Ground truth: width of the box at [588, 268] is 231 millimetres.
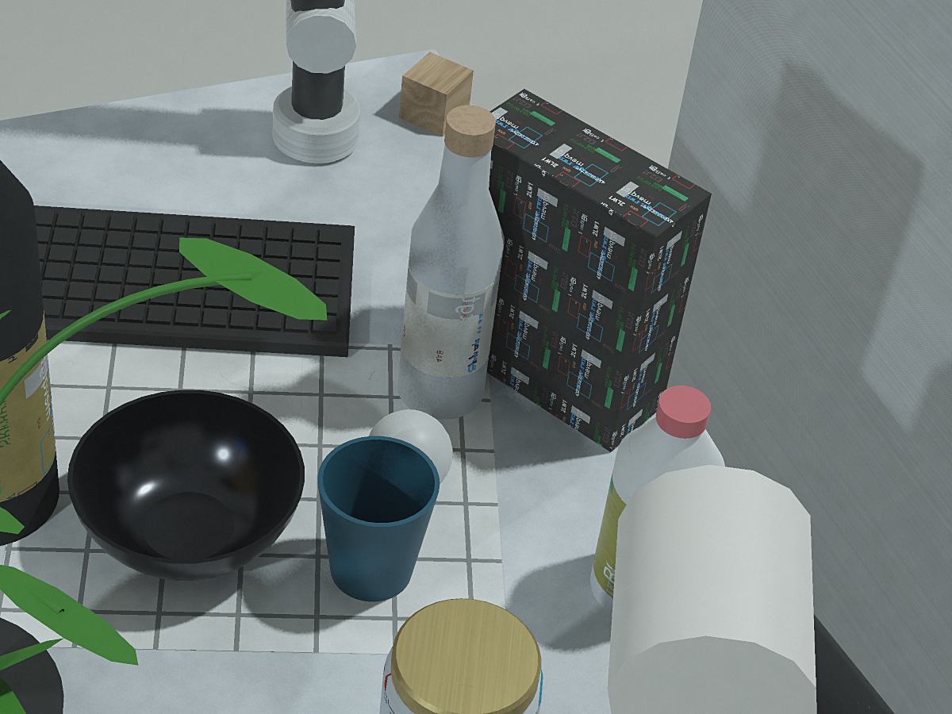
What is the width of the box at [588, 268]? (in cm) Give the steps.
Actual size = 23.1 cm, as given
So the width is 23.1 cm.
